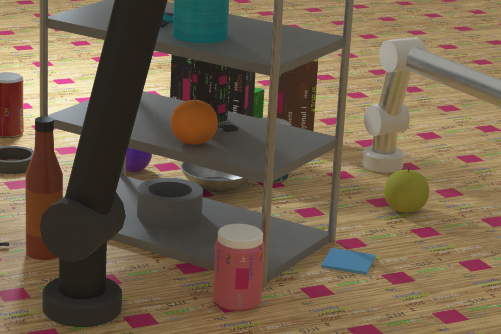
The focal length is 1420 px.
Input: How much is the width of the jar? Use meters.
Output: 0.07 m
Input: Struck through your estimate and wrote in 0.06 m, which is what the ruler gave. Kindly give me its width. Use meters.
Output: 0.06 m
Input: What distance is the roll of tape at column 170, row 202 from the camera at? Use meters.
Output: 1.98 m
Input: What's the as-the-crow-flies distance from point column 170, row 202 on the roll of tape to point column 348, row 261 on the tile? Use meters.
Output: 0.26 m
